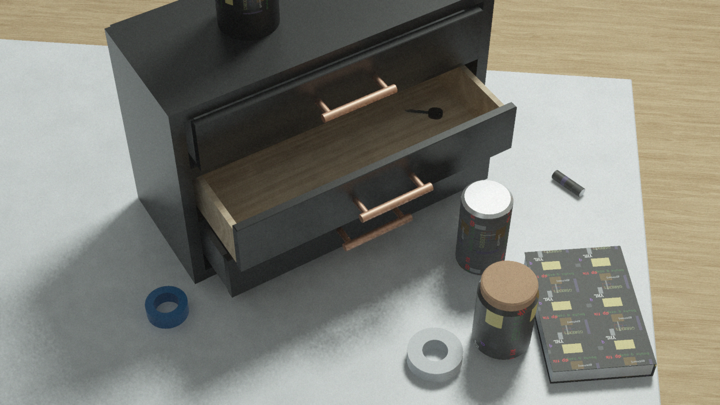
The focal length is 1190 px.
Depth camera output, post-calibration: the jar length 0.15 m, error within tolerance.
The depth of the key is 1.89 m.
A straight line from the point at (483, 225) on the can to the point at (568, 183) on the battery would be 0.27 m long.
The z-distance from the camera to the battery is 1.96 m.
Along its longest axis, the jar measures 0.15 m.
